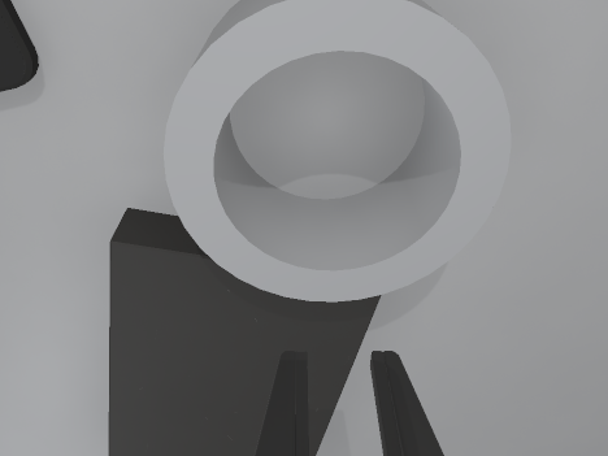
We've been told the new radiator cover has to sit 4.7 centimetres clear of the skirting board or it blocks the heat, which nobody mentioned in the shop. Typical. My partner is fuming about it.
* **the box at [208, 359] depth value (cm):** 23.1
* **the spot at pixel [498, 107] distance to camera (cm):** 14
